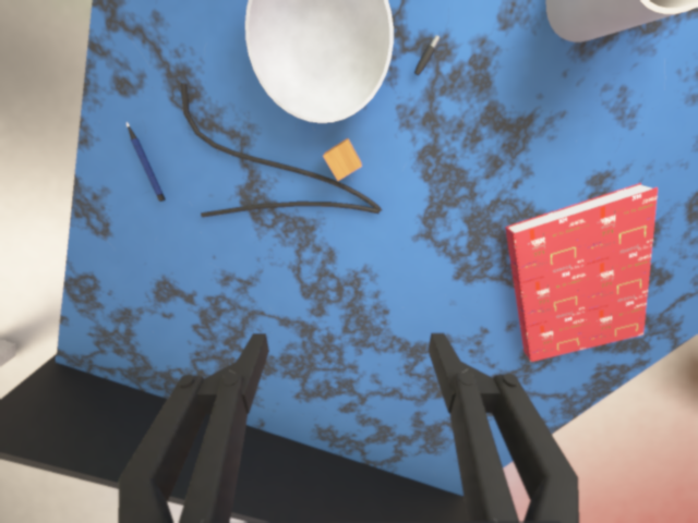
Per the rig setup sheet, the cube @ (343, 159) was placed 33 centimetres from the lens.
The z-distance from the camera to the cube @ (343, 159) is 33 centimetres.
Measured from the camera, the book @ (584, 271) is 40 centimetres away.
